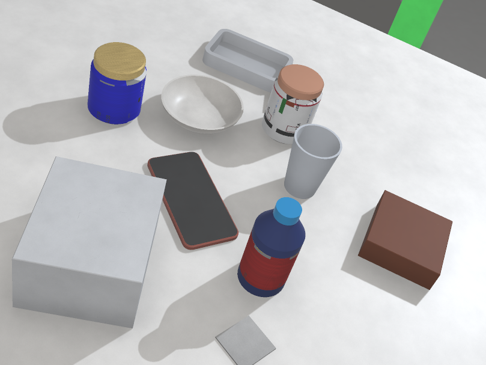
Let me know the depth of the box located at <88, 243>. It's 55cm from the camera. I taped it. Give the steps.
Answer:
Depth ≈ 55.0 cm, as given
There's nothing to calculate: the depth is 55.0 cm.
